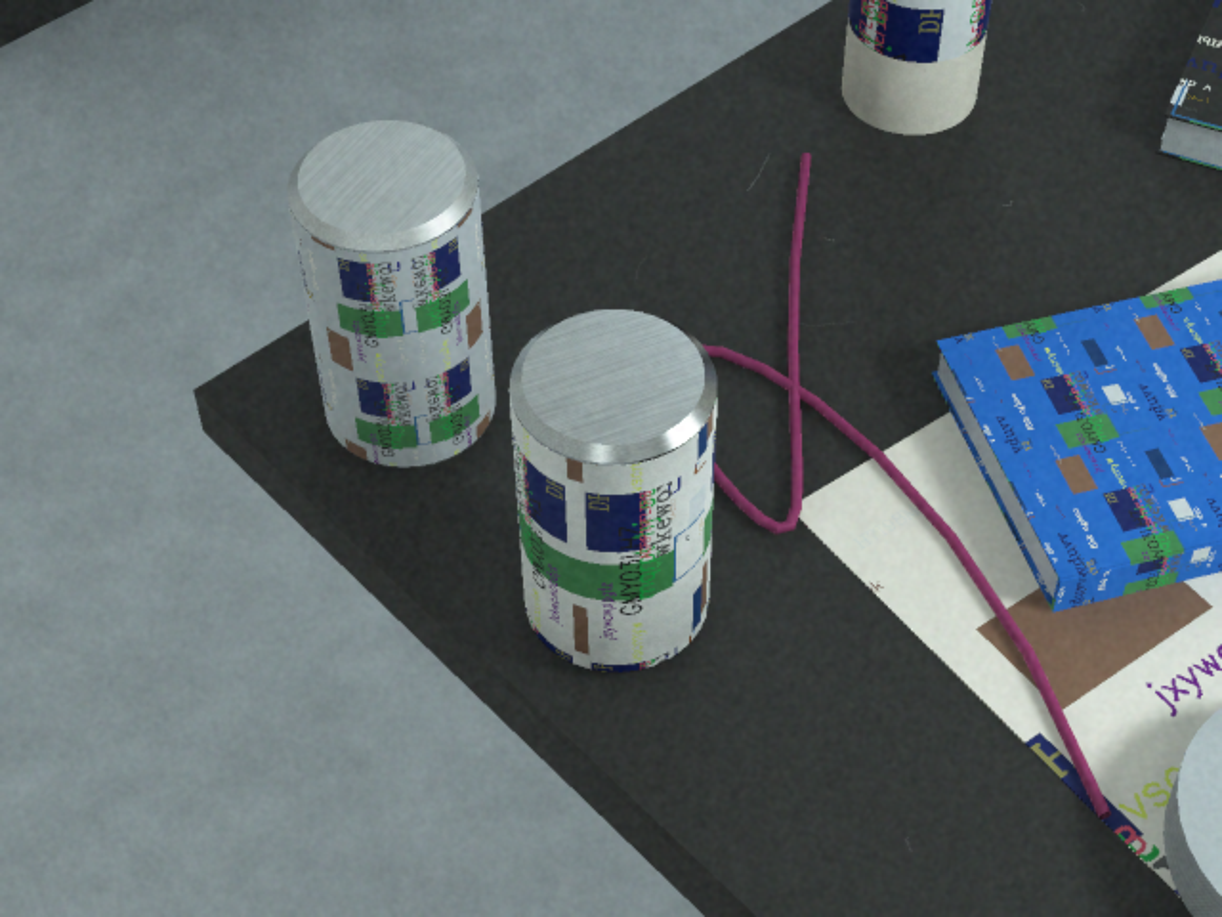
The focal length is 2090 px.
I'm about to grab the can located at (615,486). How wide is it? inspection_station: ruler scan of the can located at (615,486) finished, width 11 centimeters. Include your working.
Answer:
Physical size: about 11.0 cm (your figure)
There's nothing to calculate: the width is 11.0 cm.
